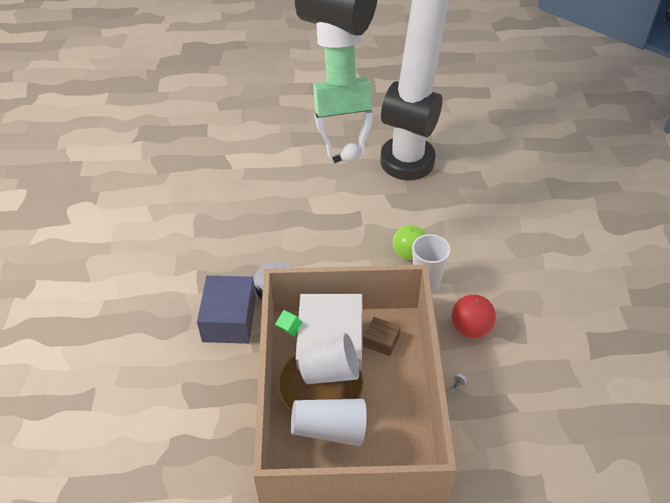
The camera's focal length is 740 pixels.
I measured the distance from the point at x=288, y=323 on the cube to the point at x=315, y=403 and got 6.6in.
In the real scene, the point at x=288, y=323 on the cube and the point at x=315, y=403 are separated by 6.6in, point to point.
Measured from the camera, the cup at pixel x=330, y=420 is 46in away.
